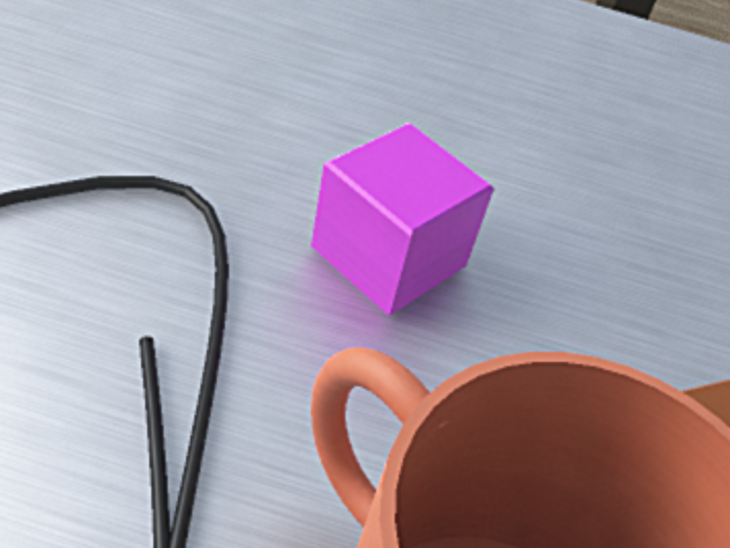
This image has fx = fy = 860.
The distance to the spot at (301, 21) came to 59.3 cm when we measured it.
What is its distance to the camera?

59.3 cm.

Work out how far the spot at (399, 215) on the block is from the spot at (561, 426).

13.9 cm.

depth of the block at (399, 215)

38.8 cm.

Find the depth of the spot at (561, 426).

28.3 cm.

